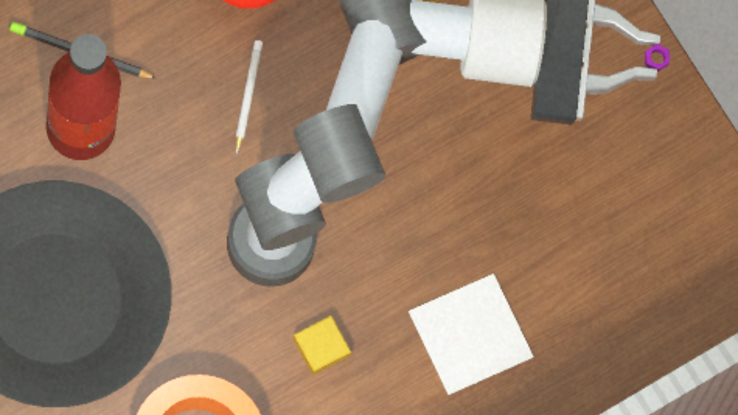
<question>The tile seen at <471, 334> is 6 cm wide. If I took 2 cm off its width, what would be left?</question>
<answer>It works out to 4 cm.</answer>
